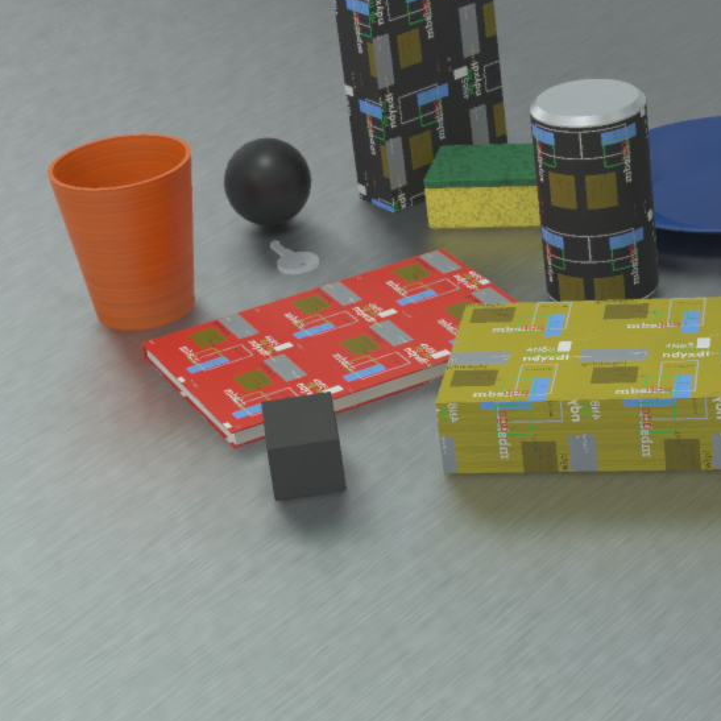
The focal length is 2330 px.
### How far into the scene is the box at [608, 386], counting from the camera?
46.3 inches

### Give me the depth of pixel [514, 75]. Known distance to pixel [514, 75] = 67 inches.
67 inches

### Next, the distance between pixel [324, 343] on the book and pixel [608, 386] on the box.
8.4 inches

